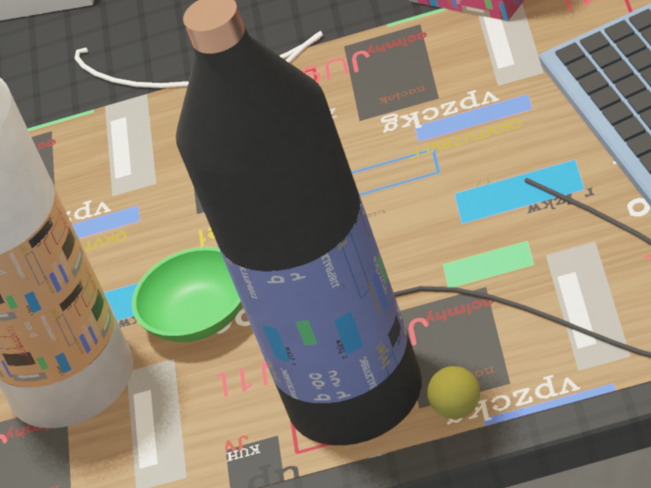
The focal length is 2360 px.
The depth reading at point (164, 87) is 5.7 feet.
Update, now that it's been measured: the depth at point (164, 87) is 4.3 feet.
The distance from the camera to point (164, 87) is 4.3 feet.
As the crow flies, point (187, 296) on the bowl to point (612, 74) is 0.8 feet.
